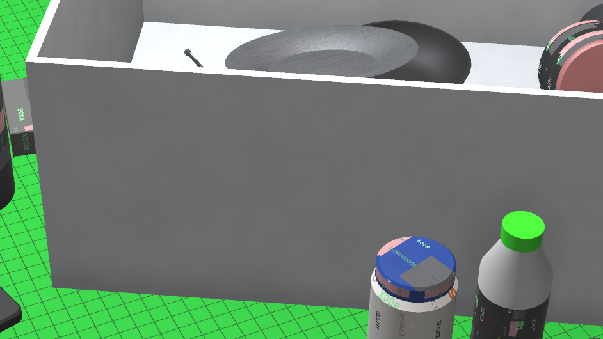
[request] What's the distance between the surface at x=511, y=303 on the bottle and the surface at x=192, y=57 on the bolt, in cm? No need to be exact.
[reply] 50 centimeters
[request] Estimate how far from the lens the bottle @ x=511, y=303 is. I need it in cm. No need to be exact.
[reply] 101 centimeters
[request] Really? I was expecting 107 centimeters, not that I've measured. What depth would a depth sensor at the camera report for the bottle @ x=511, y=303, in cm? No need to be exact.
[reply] 101 centimeters
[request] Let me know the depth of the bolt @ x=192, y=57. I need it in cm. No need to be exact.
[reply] 139 centimeters
